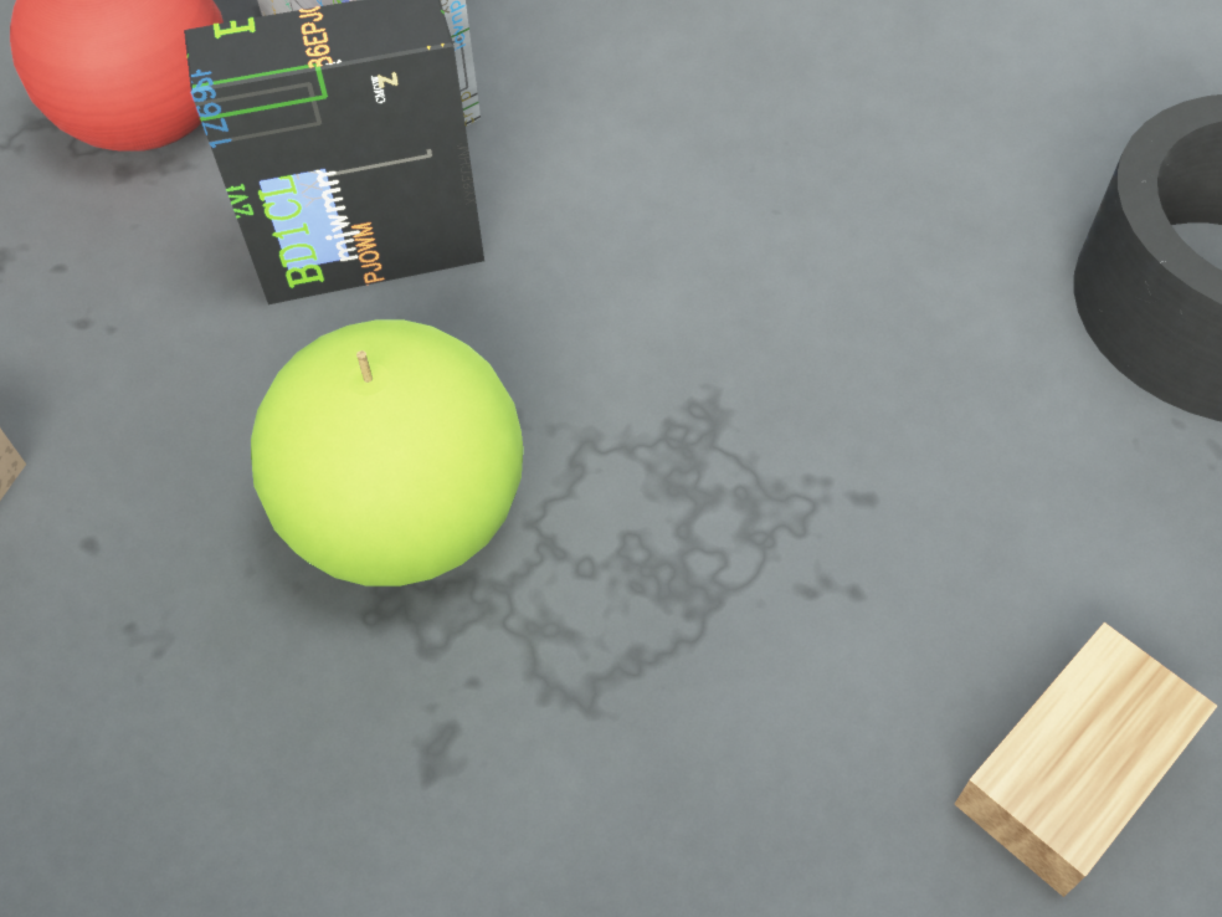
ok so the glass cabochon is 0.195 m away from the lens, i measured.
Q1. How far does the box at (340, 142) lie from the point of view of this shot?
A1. 0.385 m

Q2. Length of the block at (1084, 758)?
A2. 0.064 m

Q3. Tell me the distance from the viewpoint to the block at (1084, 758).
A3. 0.324 m

